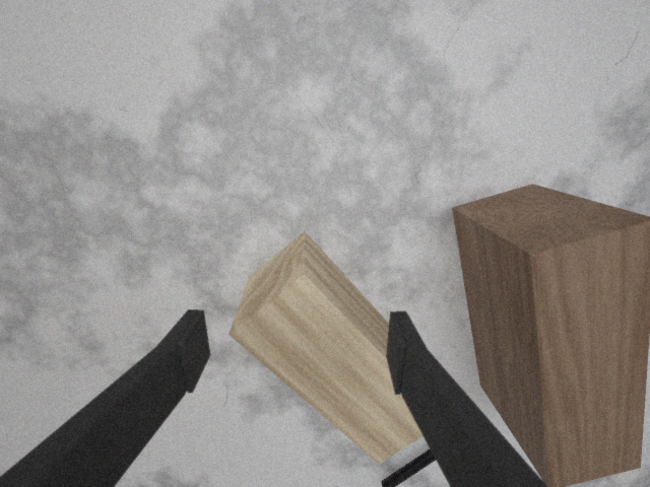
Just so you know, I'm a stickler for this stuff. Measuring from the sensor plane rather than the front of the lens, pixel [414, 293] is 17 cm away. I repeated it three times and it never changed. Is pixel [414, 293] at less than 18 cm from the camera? yep
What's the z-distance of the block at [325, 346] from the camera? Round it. about 12 cm
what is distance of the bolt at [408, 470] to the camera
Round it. about 20 cm
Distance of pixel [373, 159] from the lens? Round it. about 15 cm
